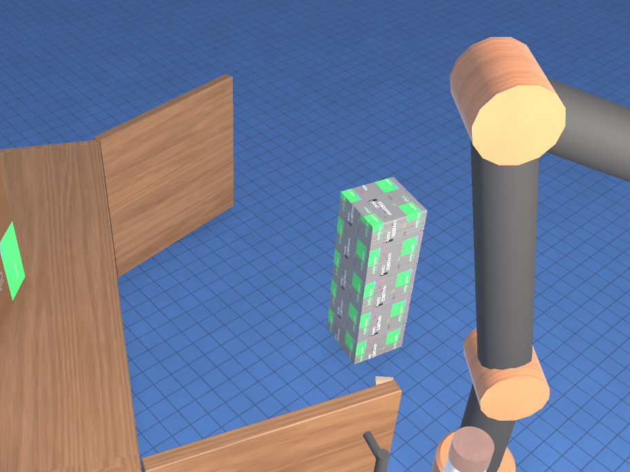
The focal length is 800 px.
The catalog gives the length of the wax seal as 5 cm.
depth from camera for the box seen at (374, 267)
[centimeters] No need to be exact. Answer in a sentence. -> The depth at the box seen at (374, 267) is 92 cm.
